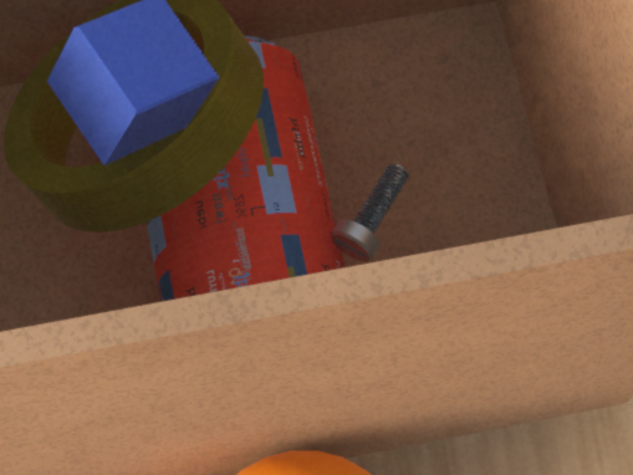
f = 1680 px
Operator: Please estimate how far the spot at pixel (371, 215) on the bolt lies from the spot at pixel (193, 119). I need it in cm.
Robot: 9.4 centimetres
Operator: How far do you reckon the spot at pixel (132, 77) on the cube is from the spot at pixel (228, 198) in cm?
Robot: 10.3 centimetres
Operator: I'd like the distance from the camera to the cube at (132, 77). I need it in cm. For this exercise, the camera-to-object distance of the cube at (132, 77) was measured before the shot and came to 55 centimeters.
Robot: 55 centimetres
